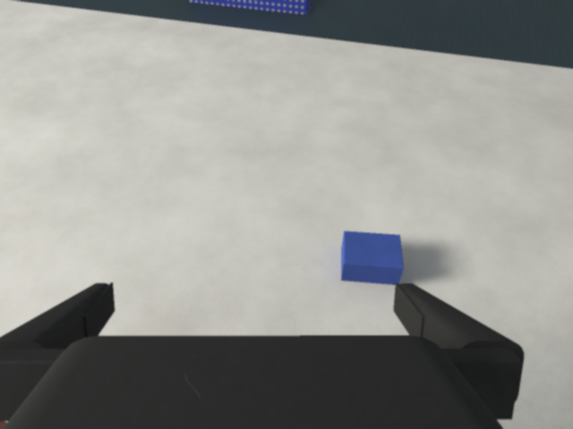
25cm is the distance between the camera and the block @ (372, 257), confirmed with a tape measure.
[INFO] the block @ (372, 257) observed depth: 25cm
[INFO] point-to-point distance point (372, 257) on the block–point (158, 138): 19cm
